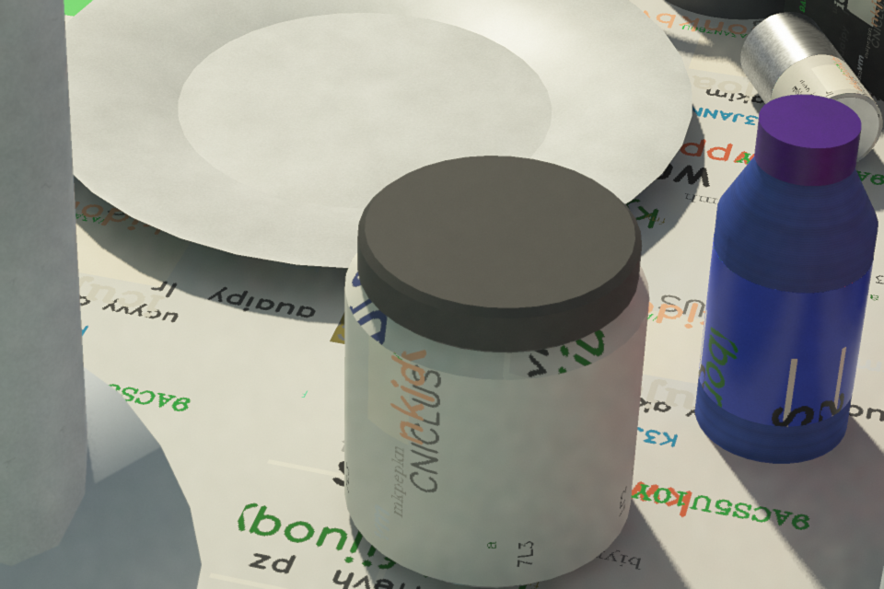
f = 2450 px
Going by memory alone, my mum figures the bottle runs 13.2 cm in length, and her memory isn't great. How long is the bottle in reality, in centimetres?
11.7

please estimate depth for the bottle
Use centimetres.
72.2

